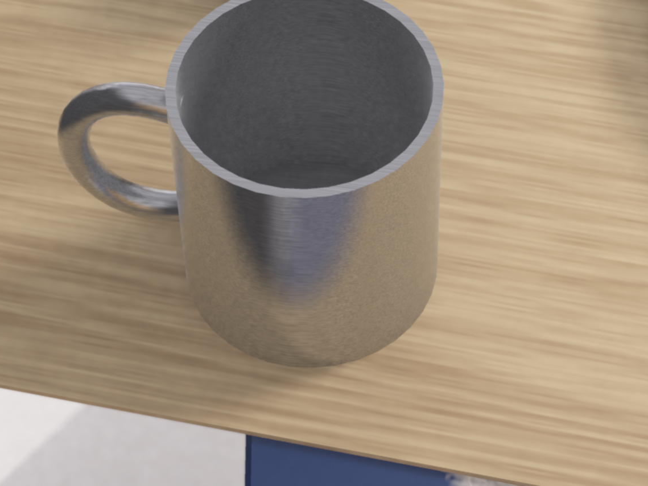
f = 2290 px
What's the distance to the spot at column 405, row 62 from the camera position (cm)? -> 67.6 cm
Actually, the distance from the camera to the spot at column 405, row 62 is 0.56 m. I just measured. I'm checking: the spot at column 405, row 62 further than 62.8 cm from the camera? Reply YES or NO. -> NO
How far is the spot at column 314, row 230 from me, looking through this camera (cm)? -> 53 cm
